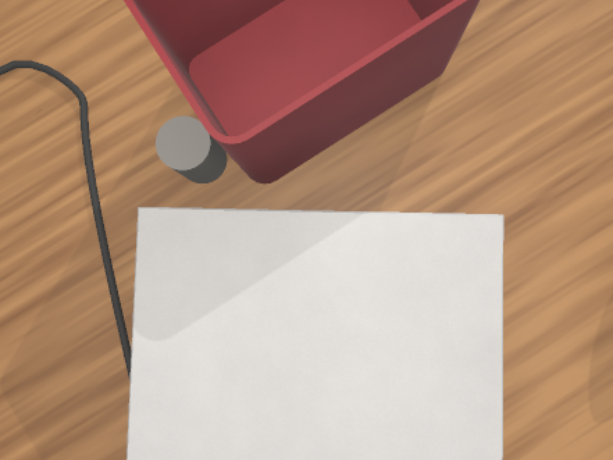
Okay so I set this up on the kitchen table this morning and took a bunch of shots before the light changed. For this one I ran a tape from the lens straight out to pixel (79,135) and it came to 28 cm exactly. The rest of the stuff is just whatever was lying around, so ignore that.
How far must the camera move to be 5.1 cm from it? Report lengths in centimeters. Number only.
22.9
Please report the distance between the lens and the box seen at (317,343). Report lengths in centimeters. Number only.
21.9
